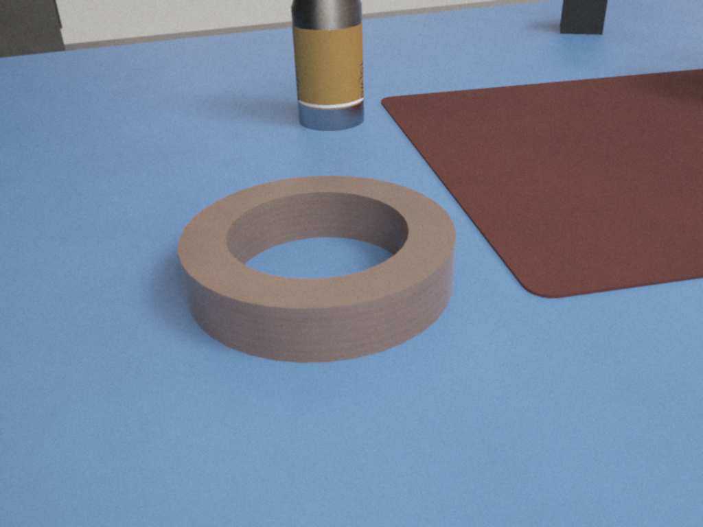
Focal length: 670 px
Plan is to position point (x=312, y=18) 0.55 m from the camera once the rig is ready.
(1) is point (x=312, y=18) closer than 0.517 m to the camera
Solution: Yes
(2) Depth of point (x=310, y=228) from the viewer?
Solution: 0.323 m
